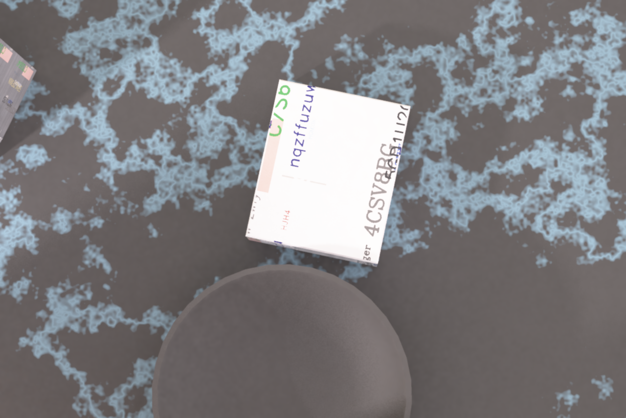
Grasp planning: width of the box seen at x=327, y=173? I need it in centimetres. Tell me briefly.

7.2 centimeters or so.

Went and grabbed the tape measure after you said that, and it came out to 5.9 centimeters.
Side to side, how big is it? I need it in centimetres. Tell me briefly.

5.9 centimeters

